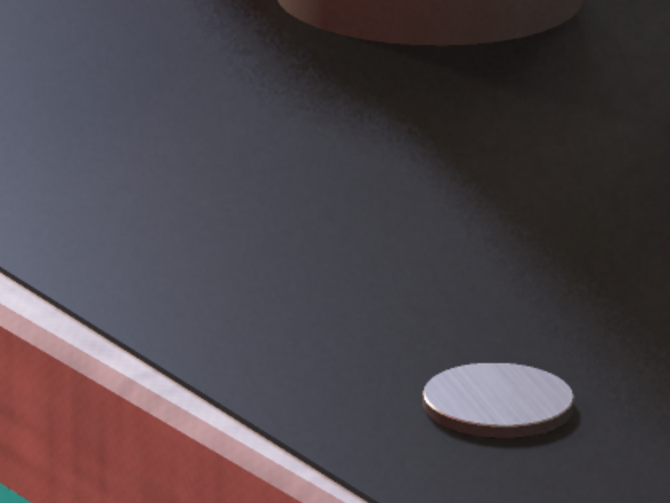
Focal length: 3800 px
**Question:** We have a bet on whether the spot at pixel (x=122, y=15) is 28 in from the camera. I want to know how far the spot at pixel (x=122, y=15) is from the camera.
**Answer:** Approx. 25.8 in.

